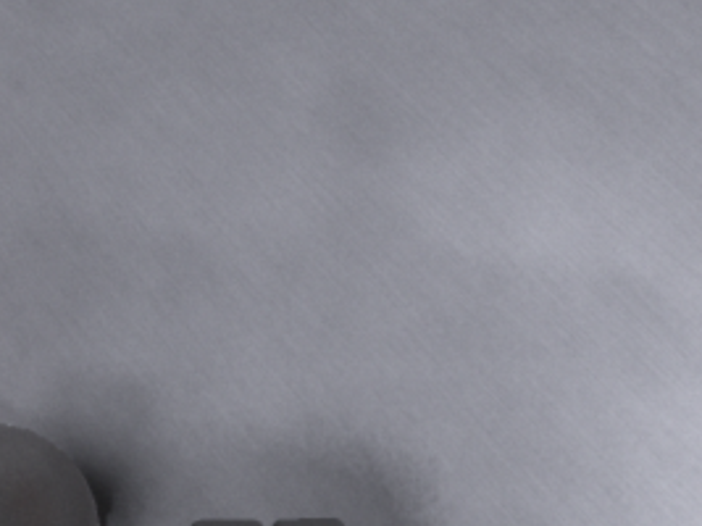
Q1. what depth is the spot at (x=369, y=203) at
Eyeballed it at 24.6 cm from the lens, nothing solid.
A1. 22 cm

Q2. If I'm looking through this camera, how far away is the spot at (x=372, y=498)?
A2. 21 cm

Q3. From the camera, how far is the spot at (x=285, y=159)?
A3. 22.5 cm

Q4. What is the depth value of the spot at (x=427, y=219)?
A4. 21.8 cm

